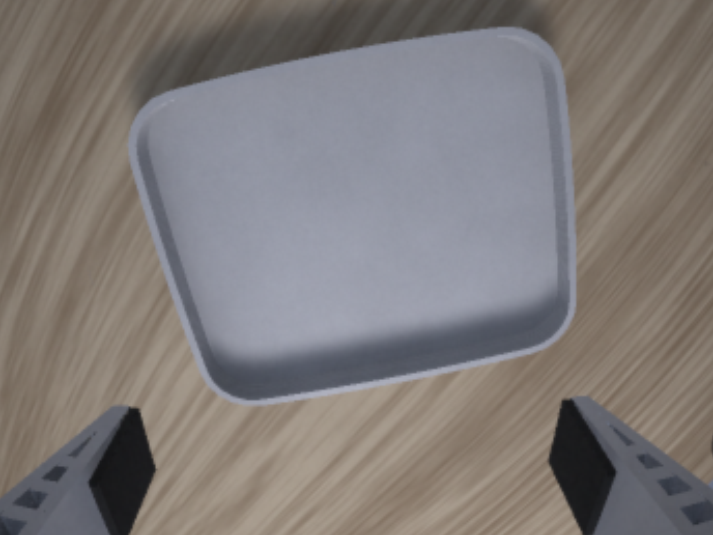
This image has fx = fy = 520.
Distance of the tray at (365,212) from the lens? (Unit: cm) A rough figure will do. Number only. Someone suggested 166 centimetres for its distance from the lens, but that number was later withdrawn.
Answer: 20
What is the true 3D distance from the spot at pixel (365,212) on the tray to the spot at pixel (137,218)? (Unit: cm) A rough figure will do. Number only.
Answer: 9
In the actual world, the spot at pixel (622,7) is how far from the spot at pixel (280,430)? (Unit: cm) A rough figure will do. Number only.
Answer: 24
